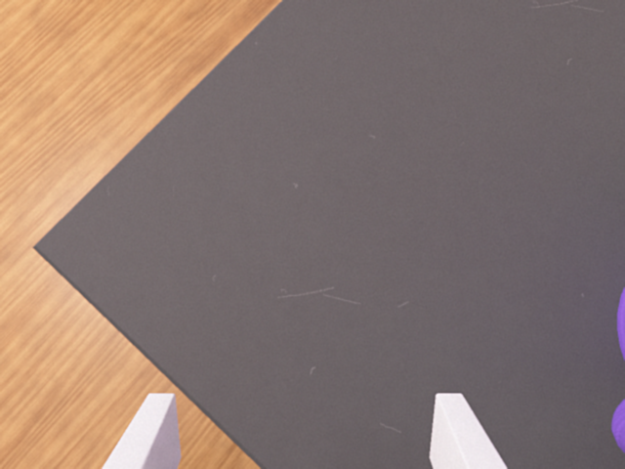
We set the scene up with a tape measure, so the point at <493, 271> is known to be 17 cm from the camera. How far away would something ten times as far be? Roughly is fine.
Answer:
That would be 170 cm.
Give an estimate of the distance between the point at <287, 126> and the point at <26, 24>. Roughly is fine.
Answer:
It comes to 118 cm.
